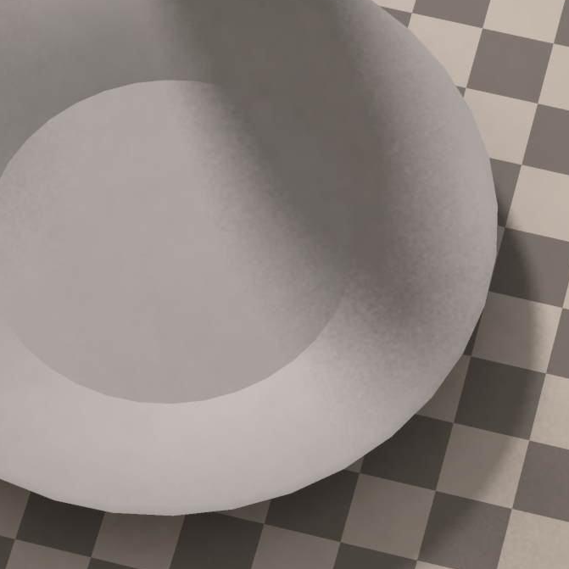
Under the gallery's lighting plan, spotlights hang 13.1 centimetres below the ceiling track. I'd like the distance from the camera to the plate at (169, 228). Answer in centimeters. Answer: 104.4 centimetres
